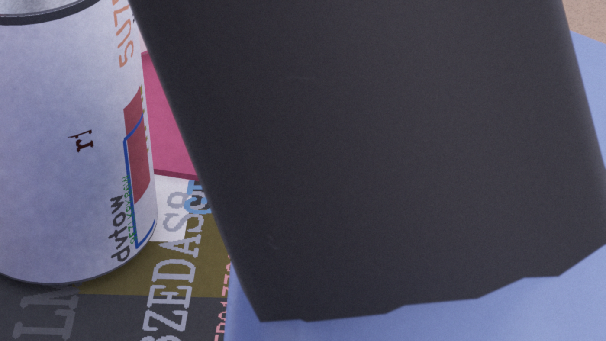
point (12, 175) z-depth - 80.5 cm.
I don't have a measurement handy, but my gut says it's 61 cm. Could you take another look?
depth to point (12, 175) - 80.5 cm.
